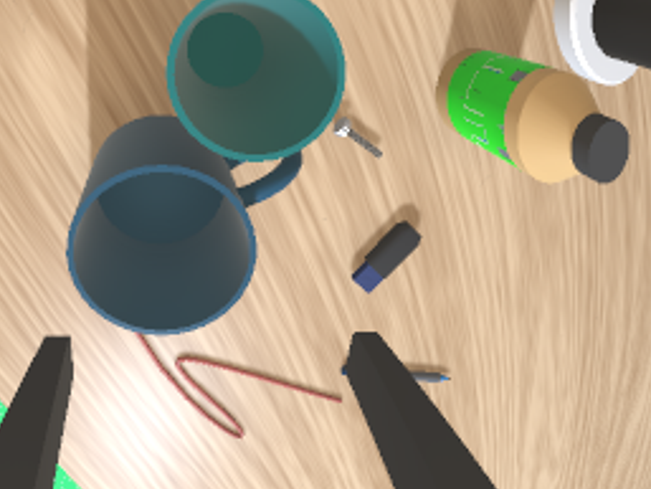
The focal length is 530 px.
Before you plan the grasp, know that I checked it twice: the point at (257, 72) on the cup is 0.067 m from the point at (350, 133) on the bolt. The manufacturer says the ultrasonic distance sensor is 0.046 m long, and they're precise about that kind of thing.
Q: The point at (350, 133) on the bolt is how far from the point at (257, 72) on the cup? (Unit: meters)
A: 0.067
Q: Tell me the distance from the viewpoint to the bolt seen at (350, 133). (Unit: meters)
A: 0.318
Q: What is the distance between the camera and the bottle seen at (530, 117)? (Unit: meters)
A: 0.25
